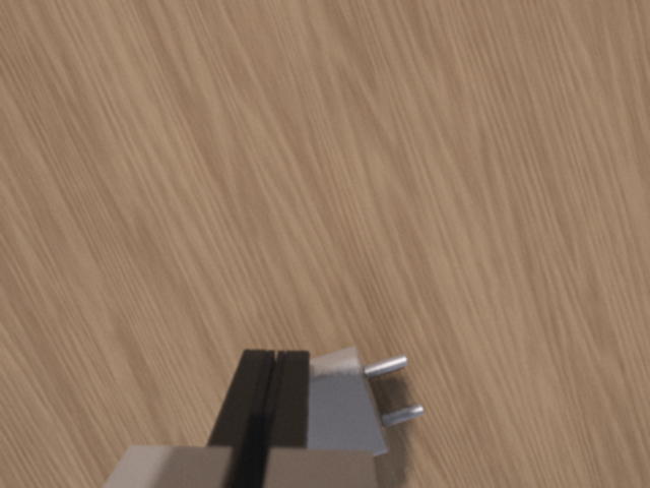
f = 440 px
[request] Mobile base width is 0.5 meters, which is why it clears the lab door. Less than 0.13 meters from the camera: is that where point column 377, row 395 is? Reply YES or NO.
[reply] NO
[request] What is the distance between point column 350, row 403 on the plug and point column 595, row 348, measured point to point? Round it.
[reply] 0.09 meters
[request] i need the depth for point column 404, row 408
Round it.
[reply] 0.15 meters
